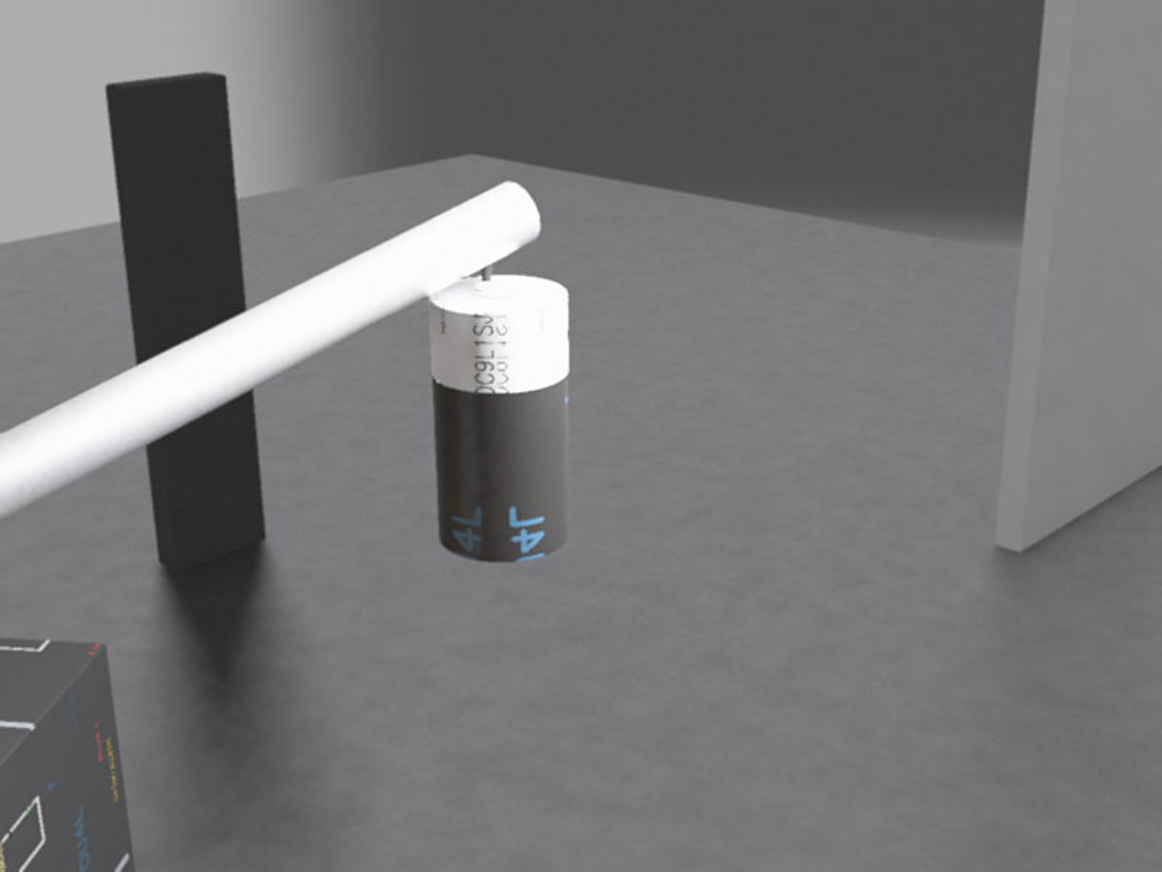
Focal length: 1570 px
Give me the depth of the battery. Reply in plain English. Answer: Somewhere near 29 cm.
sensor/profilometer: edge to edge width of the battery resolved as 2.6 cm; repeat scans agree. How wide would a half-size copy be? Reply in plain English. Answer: That would be 1.3 cm.
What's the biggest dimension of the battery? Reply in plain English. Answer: 5.6 cm end to end.
